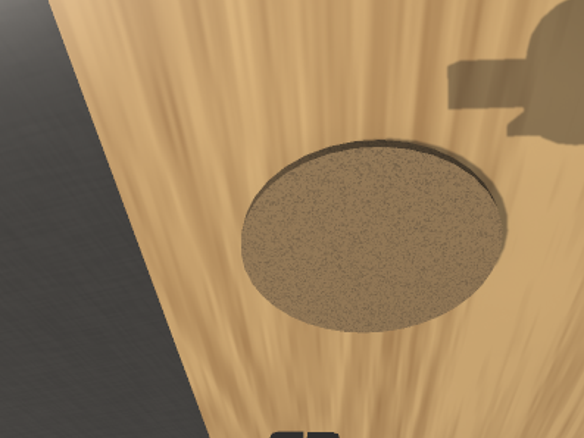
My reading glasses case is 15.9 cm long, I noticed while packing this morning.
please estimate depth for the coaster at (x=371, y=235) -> 19.5 cm
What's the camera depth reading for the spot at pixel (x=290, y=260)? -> 20.6 cm
